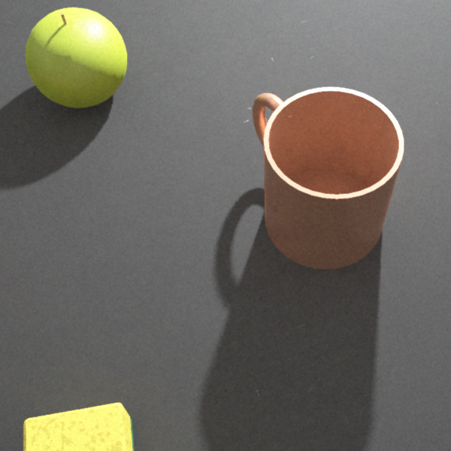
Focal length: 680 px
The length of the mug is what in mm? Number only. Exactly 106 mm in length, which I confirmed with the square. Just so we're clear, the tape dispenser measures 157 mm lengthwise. 106
